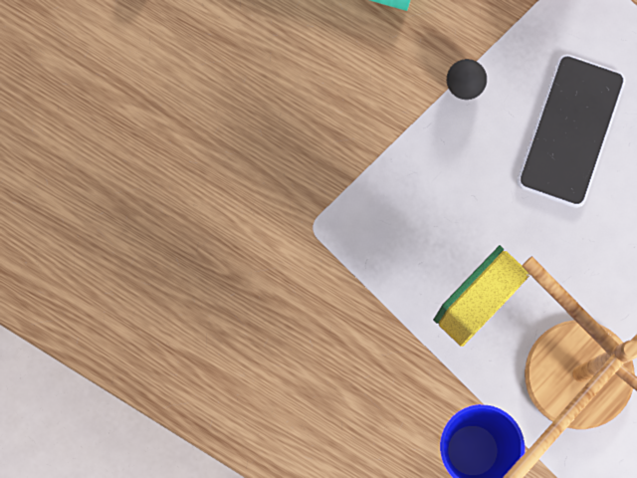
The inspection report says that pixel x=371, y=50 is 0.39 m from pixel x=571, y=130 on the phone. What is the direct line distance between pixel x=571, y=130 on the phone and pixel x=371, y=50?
0.39 m.

